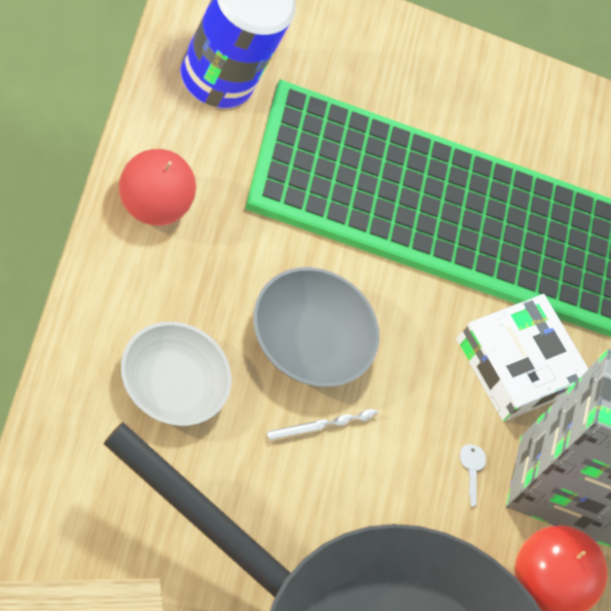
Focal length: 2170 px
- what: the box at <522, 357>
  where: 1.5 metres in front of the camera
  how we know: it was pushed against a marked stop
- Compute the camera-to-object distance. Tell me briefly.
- I'll go with the given 1.5 metres.
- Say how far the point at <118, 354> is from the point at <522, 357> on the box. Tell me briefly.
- Straight line: 0.28 metres.
